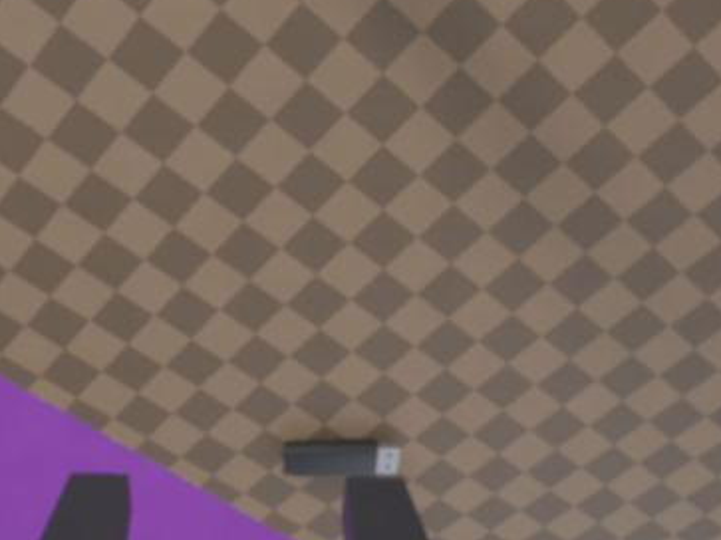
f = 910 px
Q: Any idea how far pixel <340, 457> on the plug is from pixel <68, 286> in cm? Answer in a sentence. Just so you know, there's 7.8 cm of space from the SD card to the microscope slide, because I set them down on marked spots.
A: A string stretched from pixel <340, 457> on the plug to pixel <68, 286> would measure 12.6 cm.
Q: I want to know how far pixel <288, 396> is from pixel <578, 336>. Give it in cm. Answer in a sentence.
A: The segment joining pixel <288, 396> and pixel <578, 336> has a length of 11.1 cm.
